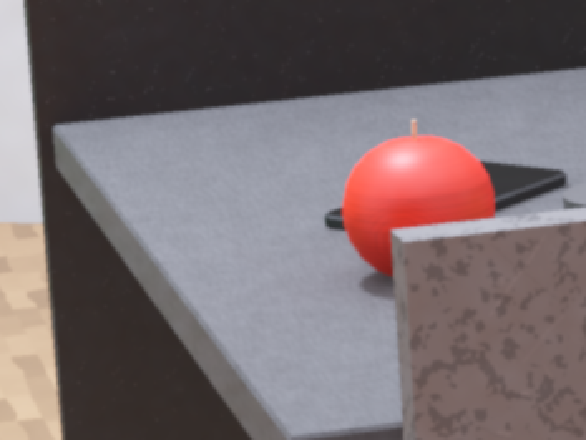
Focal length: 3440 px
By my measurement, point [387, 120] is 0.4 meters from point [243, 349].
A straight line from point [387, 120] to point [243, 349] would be 0.4 meters long.
